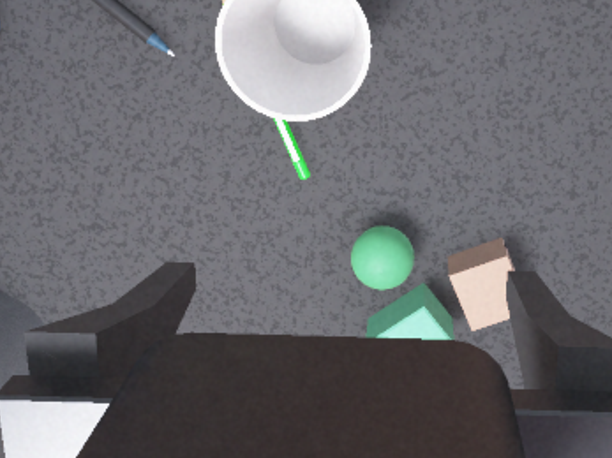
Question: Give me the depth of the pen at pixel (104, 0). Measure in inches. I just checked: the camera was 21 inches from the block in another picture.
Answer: roughly 19 inches

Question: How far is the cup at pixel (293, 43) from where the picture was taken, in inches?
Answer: roughly 18.9 inches

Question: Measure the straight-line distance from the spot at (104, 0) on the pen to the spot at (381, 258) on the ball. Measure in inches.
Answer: roughly 9.5 inches

